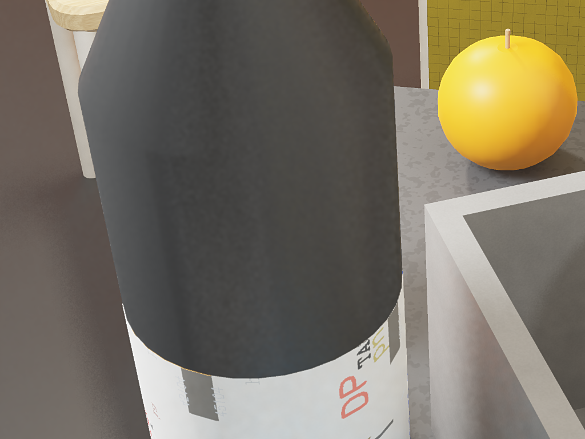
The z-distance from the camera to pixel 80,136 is 1.873 meters.
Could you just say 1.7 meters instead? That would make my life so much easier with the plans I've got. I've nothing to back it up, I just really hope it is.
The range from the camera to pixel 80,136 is 1.873 meters.
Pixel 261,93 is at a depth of 0.335 meters.
